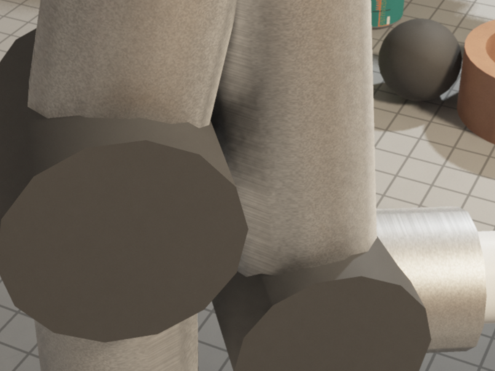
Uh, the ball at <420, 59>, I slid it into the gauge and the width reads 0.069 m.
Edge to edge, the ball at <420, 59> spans 0.069 m.
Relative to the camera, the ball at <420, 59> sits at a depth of 0.94 m.
